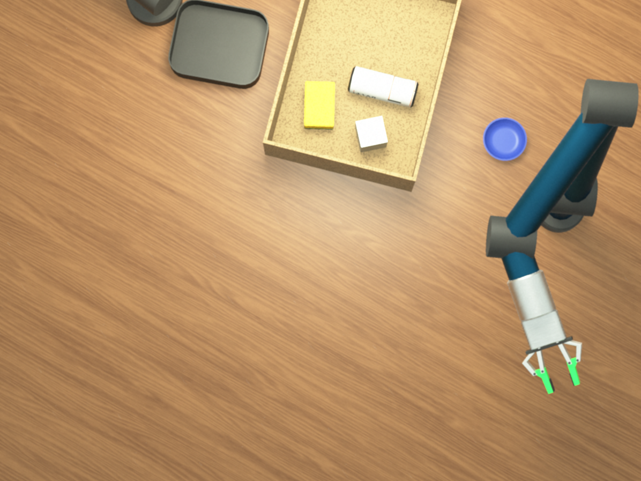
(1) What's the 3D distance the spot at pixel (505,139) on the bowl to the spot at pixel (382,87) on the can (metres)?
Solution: 0.27 m
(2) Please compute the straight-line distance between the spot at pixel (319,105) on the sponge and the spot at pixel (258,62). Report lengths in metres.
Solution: 0.16 m
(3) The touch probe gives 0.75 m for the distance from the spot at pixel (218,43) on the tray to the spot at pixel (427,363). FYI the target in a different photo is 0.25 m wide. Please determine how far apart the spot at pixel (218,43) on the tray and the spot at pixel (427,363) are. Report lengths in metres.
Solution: 0.75 m
